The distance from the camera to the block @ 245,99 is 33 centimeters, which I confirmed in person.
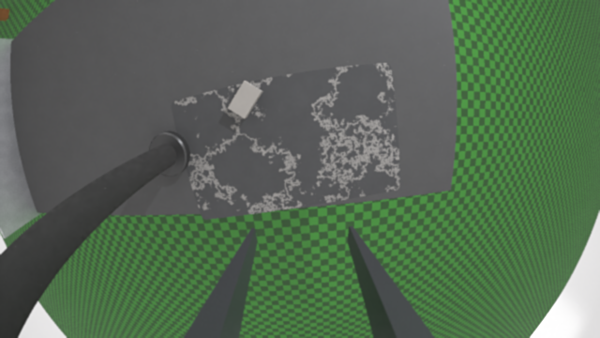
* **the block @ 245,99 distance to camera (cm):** 33
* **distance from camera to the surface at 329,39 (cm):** 32
